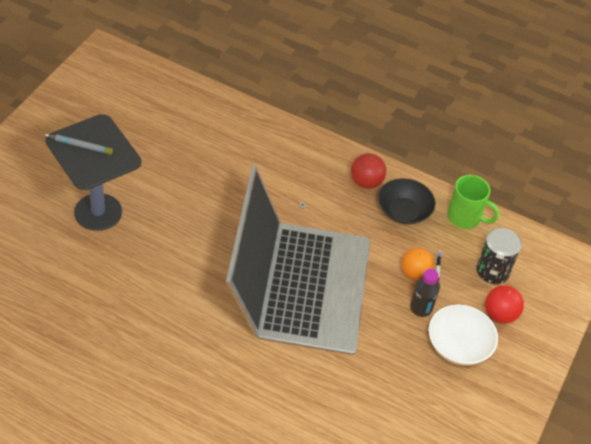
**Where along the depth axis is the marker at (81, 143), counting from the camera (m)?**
The distance between the lens and the marker at (81, 143) is 2.24 m.

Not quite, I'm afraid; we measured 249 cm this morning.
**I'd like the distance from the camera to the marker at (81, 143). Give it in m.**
The marker at (81, 143) has a depth from the camera of 2.49 m.

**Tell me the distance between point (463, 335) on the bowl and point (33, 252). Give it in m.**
The direct distance between point (463, 335) on the bowl and point (33, 252) works out to 1.01 m.

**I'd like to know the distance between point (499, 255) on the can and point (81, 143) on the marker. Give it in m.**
From point (499, 255) on the can to point (81, 143) on the marker it is 0.98 m.

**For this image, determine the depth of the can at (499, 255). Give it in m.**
The distance from the camera to the can at (499, 255) is 2.55 m.

